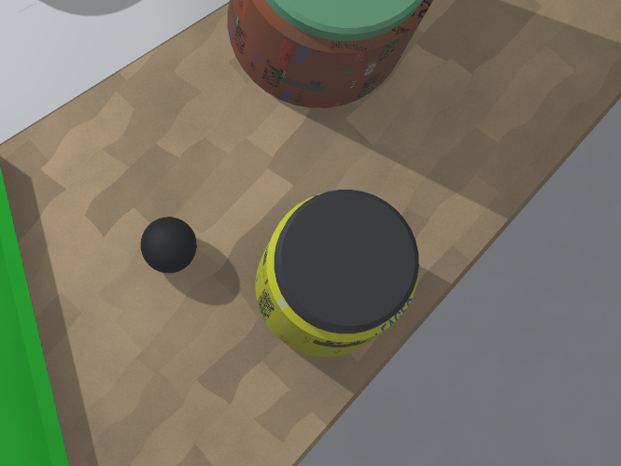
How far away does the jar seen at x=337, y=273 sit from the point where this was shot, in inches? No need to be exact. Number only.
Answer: 29
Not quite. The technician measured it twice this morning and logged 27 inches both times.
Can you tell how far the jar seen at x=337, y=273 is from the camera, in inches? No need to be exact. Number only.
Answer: 27
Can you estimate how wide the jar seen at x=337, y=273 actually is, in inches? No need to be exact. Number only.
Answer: 2
